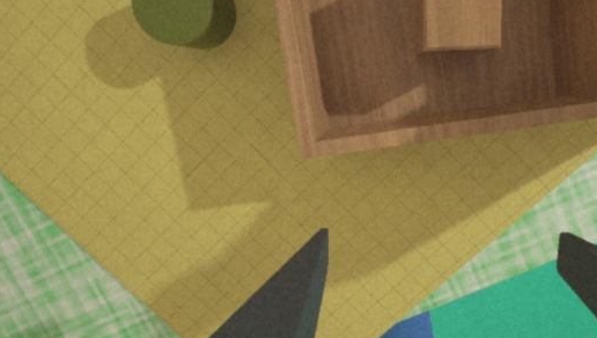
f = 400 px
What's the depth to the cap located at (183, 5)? 20.2 centimetres
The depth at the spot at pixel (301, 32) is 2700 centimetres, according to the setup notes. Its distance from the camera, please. I think there's been a mix-up: it looks like 18.3 centimetres, not 2700 centimetres.
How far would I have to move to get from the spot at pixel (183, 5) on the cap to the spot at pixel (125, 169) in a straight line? 11 centimetres
